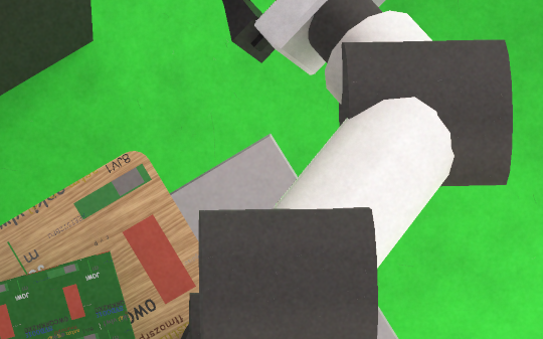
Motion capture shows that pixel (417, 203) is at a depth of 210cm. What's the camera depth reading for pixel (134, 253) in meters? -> 2.53m.
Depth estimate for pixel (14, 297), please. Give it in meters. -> 2.45m.
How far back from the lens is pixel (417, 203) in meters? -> 2.1m.
